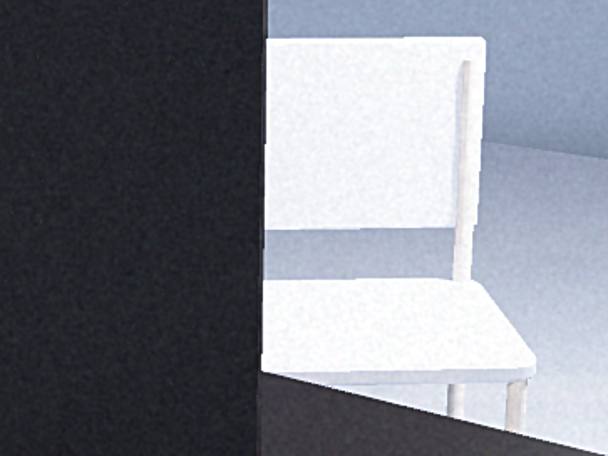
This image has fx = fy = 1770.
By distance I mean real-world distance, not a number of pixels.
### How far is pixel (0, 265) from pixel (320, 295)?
2102 mm

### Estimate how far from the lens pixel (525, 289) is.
4411 mm

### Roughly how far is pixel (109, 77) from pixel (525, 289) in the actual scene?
3817 mm

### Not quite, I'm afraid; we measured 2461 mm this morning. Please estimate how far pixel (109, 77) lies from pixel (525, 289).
2461 mm

